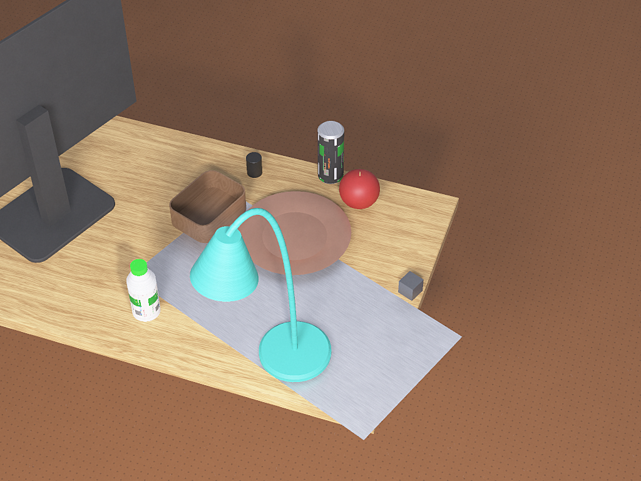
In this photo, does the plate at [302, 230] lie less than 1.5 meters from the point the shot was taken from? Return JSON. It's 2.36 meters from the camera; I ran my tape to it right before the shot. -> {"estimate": false}
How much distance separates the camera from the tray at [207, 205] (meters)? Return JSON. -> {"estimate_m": 2.41}
